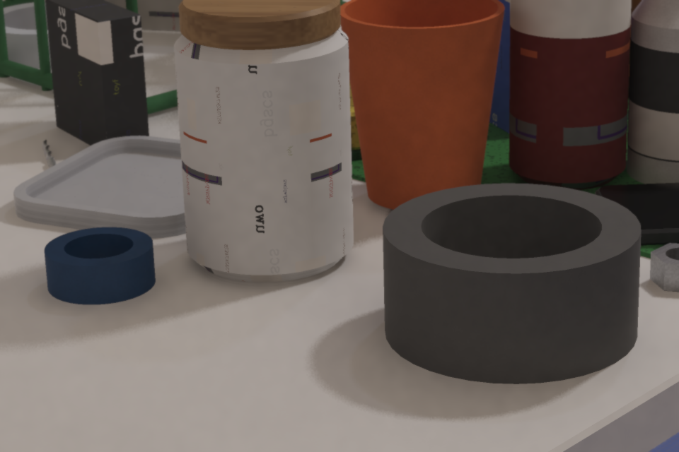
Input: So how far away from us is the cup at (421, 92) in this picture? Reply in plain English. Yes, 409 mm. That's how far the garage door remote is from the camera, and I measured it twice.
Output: Looks like 850 mm.
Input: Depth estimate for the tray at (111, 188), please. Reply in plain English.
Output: Roughly 927 mm from the viewpoint.
